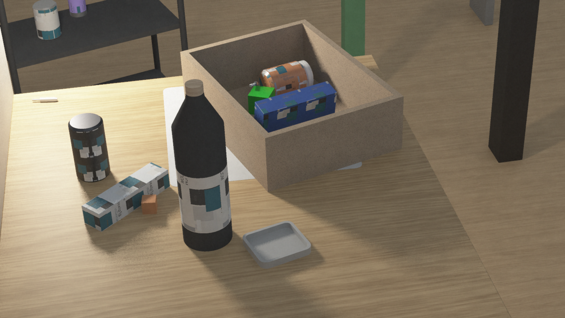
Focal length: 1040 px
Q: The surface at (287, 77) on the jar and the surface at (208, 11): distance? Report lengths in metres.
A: approximately 2.72 m
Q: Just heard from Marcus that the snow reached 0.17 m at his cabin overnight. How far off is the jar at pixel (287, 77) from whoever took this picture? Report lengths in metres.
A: approximately 2.22 m
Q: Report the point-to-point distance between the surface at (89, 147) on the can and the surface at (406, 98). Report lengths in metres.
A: approximately 2.33 m
